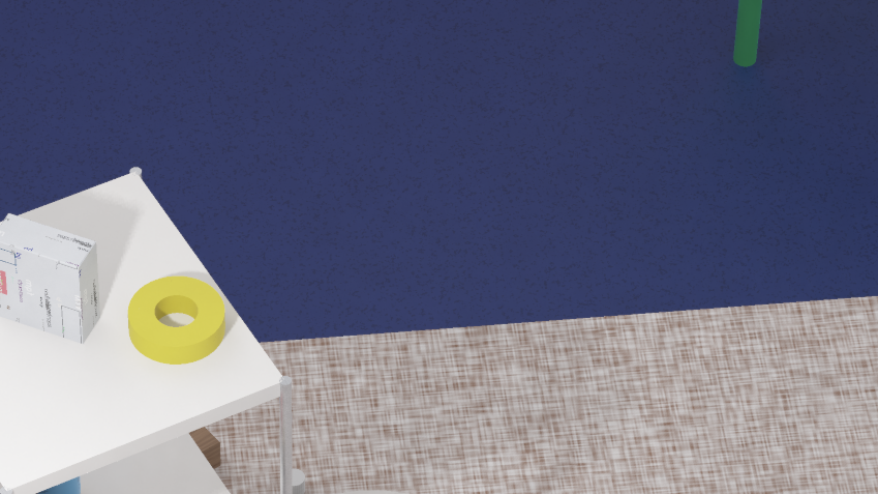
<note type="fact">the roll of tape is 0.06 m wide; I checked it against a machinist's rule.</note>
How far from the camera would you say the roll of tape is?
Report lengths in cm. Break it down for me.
Real span ≈ 6.0 cm (your figure)
Edges: (128, 320), (224, 320)
Apparent span = 224 - 128 = 96 px
Focal length ≈ 4360 px
Depth = focal length × real span / apparent span = 4360 × 6.0 / 96 = 272.5 cm
